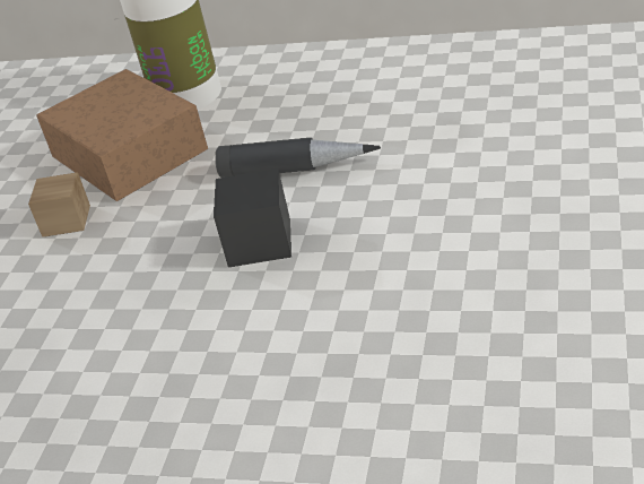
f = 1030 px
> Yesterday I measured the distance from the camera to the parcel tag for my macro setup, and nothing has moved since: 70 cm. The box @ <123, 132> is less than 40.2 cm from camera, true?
No.
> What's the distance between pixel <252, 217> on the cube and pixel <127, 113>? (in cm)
~13.7 cm.
